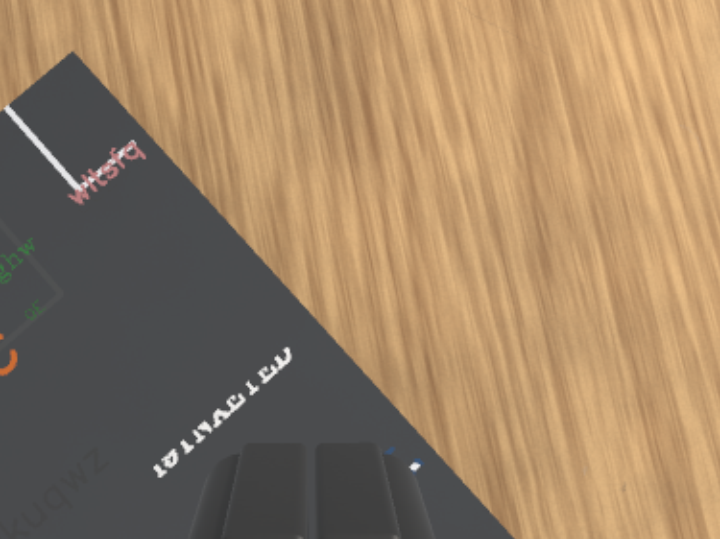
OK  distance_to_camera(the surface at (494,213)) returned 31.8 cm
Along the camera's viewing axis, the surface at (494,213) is 31.8 cm out.
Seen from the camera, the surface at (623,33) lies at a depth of 32.7 cm.
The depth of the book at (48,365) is 27.4 cm.
